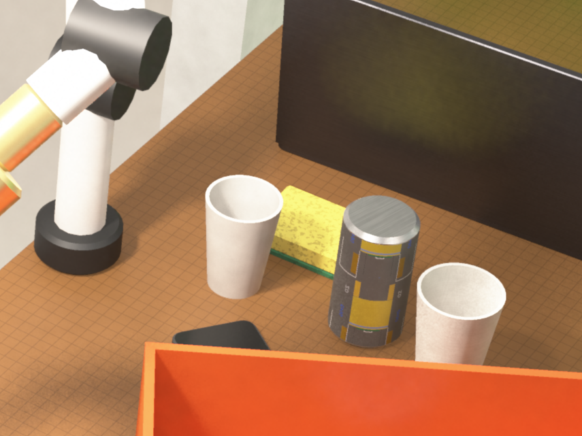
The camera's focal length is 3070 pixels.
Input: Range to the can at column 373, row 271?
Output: About 8.5 feet.
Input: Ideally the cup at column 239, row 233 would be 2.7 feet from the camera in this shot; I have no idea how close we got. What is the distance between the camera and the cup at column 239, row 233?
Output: About 8.6 feet.
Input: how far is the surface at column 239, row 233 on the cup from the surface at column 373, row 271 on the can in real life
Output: About 0.4 feet.
